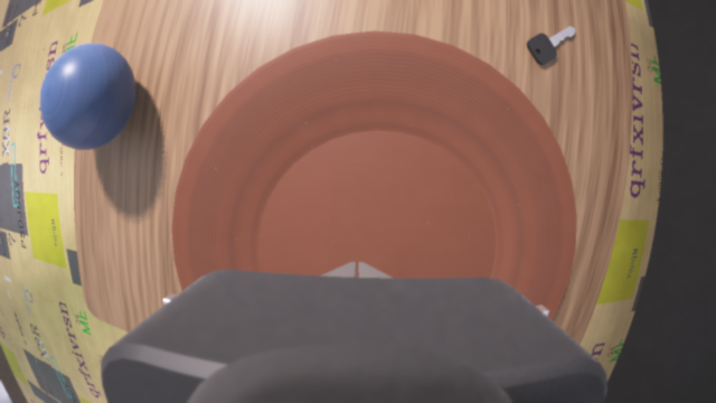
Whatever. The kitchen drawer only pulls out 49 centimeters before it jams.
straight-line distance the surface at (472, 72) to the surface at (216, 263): 17.8 centimeters.
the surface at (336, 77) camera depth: 15.1 centimeters.
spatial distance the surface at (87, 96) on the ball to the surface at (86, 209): 11.2 centimeters.
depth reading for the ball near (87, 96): 11.3 centimeters.
